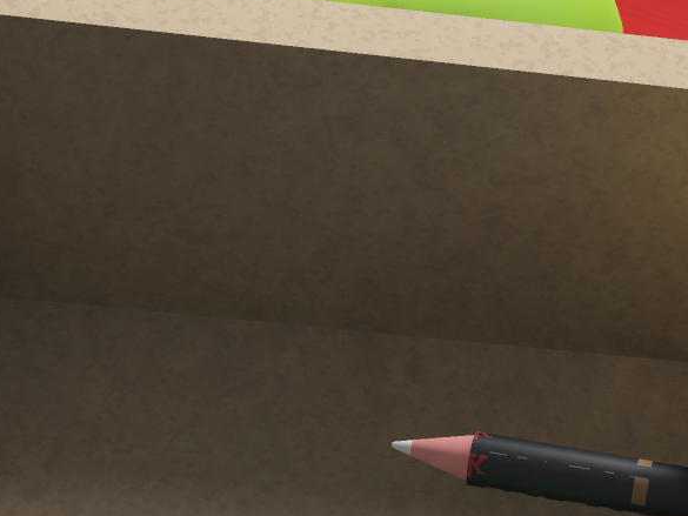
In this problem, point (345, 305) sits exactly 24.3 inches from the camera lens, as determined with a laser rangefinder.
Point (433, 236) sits 23.5 inches from the camera.
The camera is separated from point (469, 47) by 22.1 inches.
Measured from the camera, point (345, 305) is 24.3 inches away.
